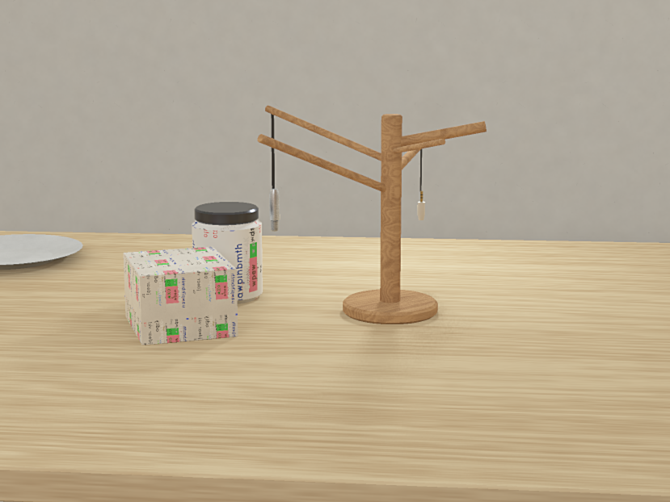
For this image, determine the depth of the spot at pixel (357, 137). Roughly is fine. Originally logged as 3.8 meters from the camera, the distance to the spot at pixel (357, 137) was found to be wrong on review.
4.9 meters

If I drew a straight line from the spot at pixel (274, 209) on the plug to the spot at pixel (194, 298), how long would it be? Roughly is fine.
0.2 meters

